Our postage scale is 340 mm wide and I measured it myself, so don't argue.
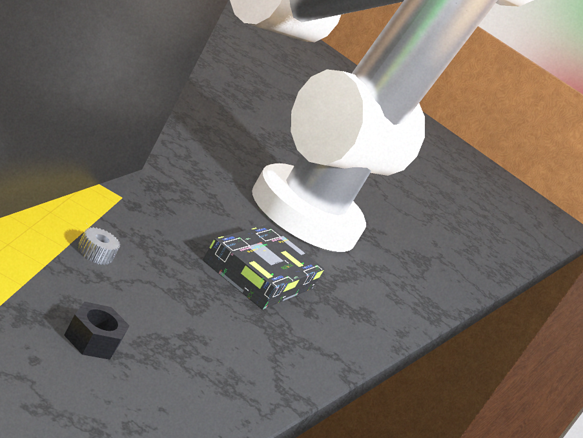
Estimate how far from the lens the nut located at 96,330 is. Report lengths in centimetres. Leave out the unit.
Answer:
70.3
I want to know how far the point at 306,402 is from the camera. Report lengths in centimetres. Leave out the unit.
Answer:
80.2
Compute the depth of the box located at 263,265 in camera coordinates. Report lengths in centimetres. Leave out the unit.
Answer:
91.7
